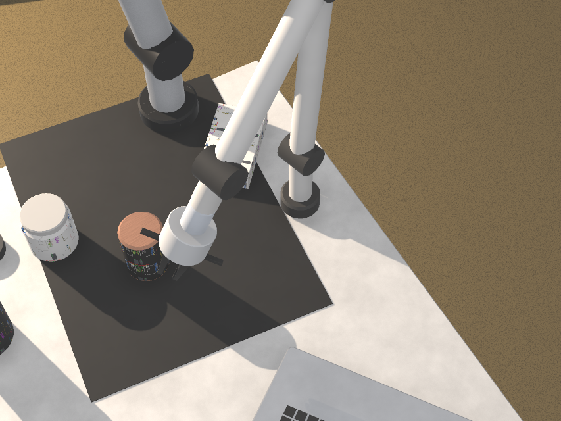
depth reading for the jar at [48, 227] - 1.58m
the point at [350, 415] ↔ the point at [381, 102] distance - 1.45m
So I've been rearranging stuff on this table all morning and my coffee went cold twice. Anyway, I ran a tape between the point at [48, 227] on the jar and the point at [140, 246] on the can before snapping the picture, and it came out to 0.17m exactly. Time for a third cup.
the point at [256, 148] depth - 1.82m
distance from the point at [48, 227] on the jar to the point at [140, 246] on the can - 0.17m
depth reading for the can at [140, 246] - 1.6m
